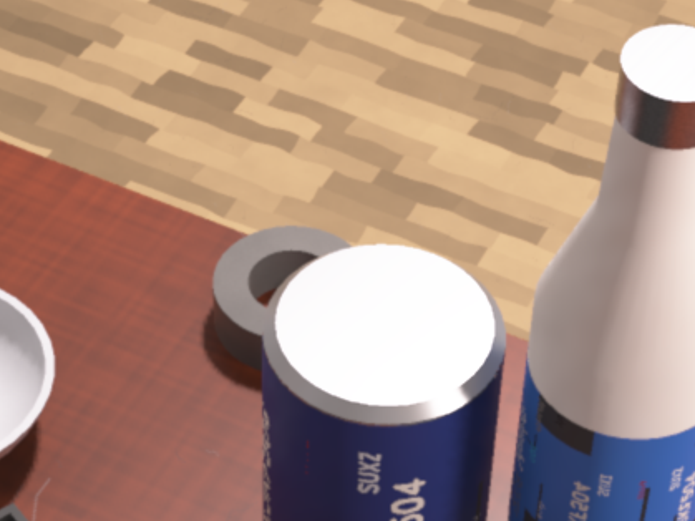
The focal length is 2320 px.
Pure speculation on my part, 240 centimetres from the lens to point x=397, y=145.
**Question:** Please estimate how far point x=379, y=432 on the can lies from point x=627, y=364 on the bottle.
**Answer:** 8 centimetres

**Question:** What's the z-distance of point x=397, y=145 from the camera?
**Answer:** 191.8 centimetres

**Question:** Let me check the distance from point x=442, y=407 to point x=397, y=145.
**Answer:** 124.4 centimetres

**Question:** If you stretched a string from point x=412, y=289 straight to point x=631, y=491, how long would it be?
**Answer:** 9.2 centimetres

